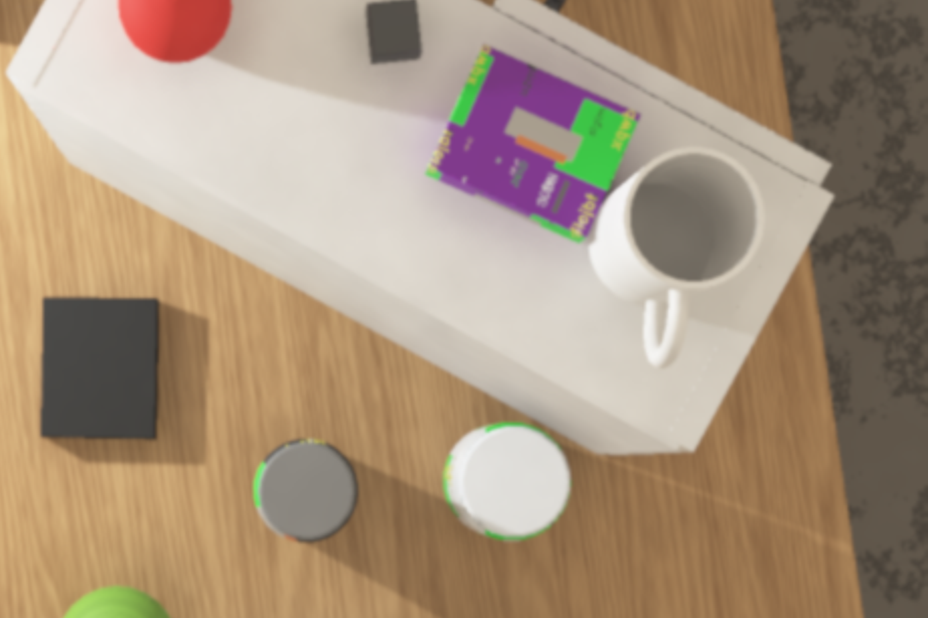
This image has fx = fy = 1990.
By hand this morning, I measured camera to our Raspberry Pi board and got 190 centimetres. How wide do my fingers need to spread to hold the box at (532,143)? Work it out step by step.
Depth ≈ 104.9 cm
Endpoints: (454, 108), (610, 178)
Span in pixels = √((610 - 454)² + (178 - 108)²) = 171 px
True span = depth × span in pixels / focal length = 104.9 × 171 / 1990 = 9.0 cm
